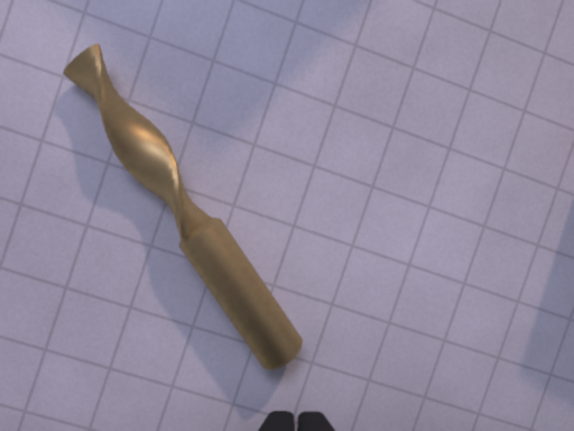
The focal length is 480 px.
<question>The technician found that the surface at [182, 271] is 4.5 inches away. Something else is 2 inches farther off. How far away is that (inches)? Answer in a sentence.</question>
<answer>It works out to 6.5 inches.</answer>
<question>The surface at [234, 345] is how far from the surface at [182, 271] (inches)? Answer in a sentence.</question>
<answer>It comes to 0.9 inches.</answer>
